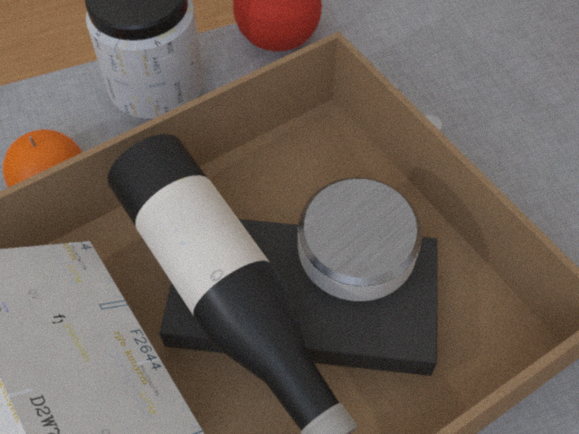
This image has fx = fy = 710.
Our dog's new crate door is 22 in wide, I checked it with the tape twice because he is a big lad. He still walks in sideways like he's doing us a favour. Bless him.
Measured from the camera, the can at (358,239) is 19 in away.
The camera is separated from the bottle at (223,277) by 17 in.
